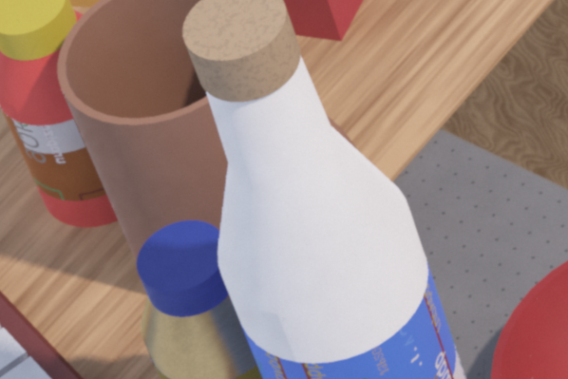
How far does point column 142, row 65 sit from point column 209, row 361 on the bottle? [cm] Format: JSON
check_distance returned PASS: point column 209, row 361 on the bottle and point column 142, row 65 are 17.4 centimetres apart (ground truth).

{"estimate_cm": 17.4}

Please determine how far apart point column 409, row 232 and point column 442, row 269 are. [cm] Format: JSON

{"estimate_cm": 20.5}

